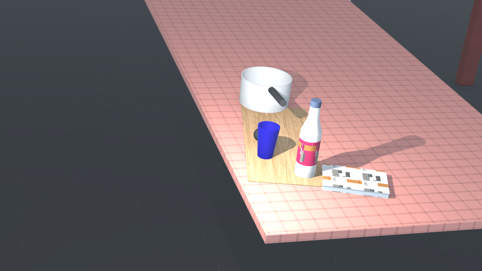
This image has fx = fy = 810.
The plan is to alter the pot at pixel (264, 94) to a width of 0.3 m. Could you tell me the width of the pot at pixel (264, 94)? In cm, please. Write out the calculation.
Distance ≈ 267.6 cm
Opposite edges: (240, 86), (289, 93)
Size in pixels = √((289 − 240)² + (93 − 86)²) = 49 px
Actual size = distance × size in pixels ÷ focal length = 267.6 × 49 ÷ 810 = 16.2 cm
